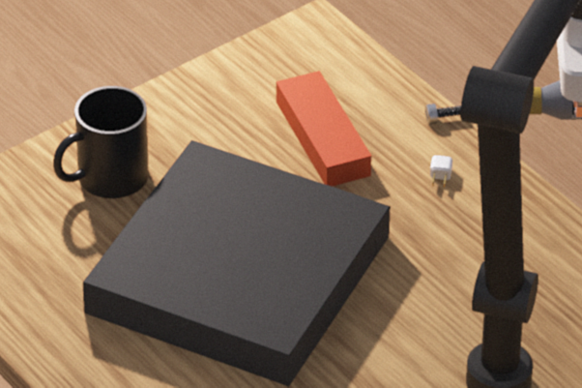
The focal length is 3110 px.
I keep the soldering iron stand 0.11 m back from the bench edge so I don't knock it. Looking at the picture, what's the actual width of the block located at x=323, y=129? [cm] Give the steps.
Depth ≈ 348.6 cm
Opposite edges: (300, 142), (346, 115)
Size in the image = √((346 - 300)² + (142 - 115)²) = 53 px
Physical size = depth · size in the image / focal length = 348.6 · 53 / 3110 = 5.9 cm
